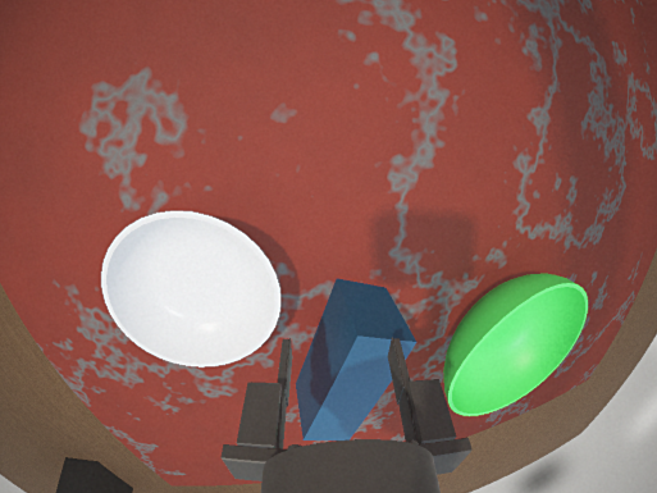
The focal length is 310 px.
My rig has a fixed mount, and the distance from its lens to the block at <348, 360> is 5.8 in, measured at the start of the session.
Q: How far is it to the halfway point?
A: That would be 2.9 in.
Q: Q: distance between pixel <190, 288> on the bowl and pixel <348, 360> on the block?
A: It comes to 3.9 in.
